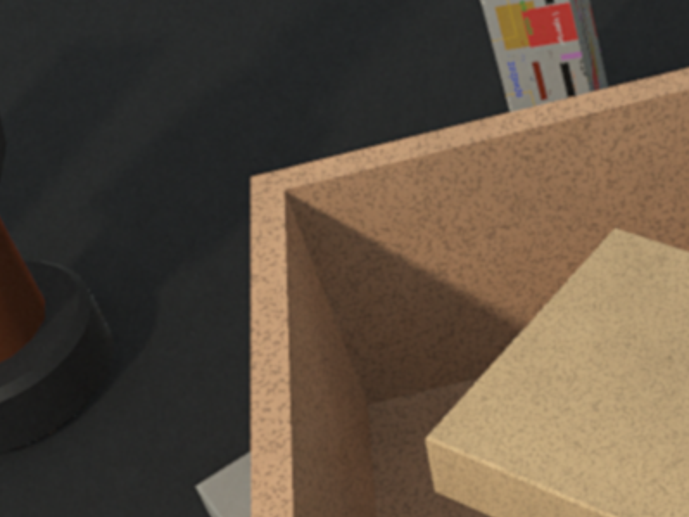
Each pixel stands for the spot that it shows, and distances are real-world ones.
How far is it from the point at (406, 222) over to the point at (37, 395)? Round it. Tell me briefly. roughly 19 cm
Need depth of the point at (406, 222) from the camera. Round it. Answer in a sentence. It's 61 cm away.
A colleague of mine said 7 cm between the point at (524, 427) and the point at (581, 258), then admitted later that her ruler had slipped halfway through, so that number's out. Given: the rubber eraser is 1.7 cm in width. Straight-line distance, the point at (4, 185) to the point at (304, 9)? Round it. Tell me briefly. Straight line: 19 cm.
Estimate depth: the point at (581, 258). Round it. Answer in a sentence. I'd estimate 62 cm.
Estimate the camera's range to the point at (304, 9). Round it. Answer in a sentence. That's 92 cm.
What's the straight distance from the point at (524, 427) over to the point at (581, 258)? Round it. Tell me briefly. Around 17 cm.
